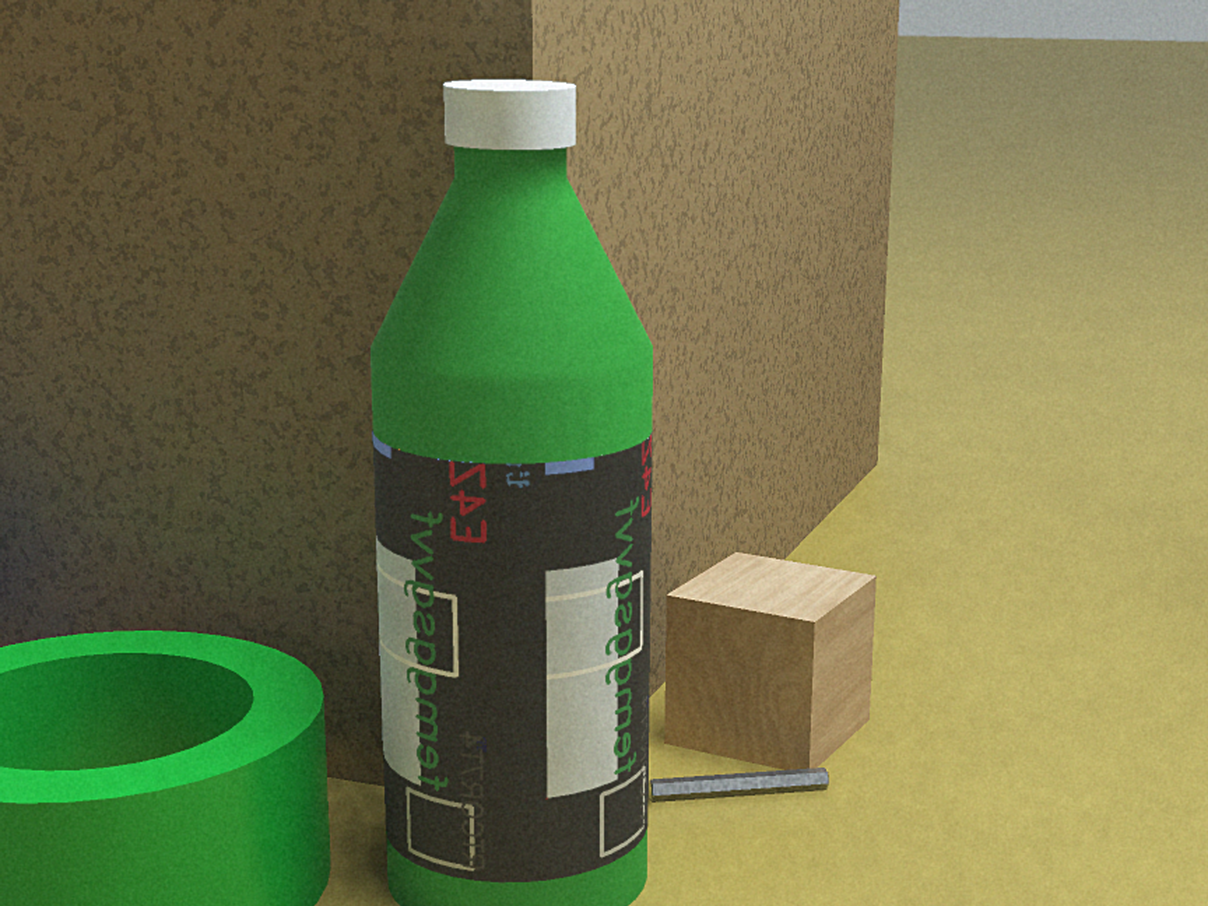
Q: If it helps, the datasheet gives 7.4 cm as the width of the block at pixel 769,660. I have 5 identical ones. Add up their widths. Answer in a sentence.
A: That would be 37 cm.
